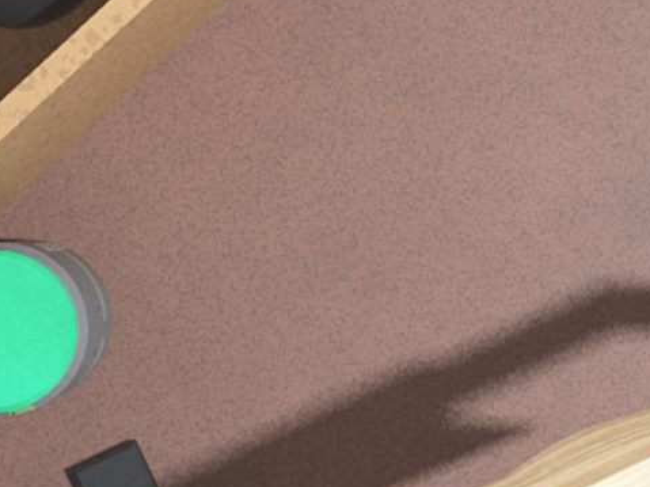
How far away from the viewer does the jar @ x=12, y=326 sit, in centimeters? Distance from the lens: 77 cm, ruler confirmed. 77 cm
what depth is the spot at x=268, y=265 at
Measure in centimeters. around 85.1 cm
